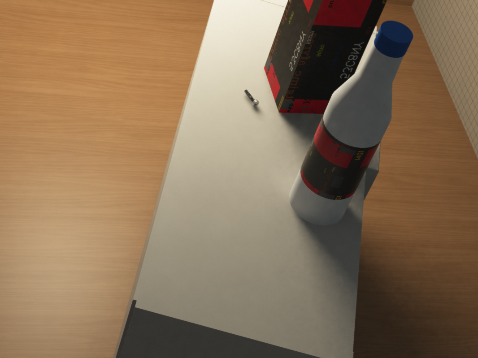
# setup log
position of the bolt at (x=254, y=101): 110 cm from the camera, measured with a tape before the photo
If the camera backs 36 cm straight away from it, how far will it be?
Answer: 146 cm
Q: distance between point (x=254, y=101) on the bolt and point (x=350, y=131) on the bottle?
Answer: 20.7 cm
